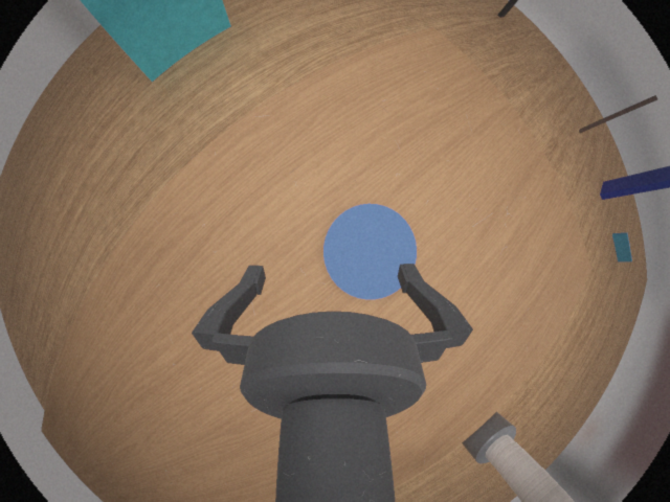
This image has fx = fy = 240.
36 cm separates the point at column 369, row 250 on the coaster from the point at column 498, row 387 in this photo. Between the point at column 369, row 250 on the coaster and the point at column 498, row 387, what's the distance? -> 36 cm
